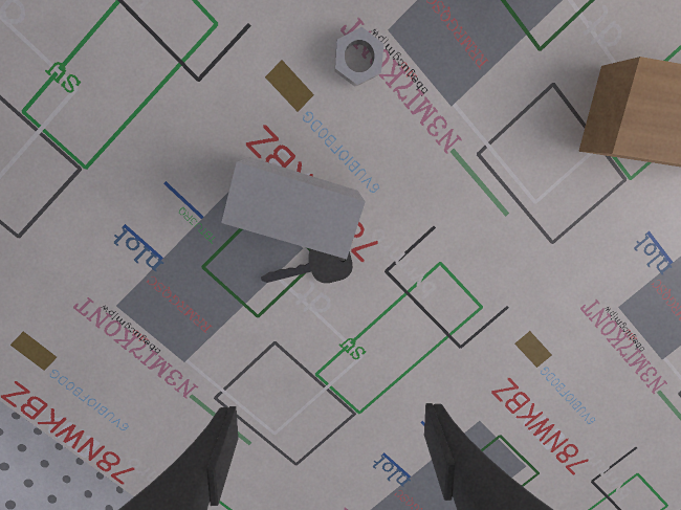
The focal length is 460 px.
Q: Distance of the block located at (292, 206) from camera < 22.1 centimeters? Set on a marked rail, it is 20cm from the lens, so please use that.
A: yep
